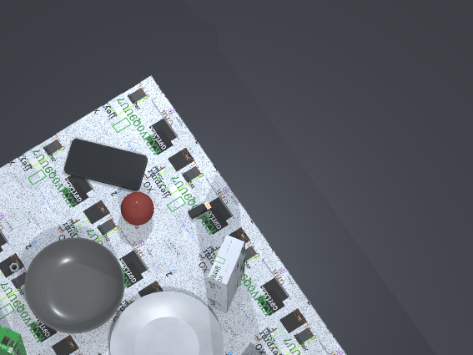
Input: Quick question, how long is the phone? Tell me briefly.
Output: Around 0.15 m, longest side.
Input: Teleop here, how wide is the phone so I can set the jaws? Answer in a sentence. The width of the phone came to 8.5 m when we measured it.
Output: Roughly 0.07 m. The 8.5 m figure must have the wrong number or unit.
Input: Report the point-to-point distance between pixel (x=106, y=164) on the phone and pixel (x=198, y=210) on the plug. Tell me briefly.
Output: 0.2 m
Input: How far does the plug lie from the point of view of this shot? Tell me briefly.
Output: About 4.55 m from the camera.
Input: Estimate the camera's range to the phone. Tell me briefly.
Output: About 4.57 m from the camera.
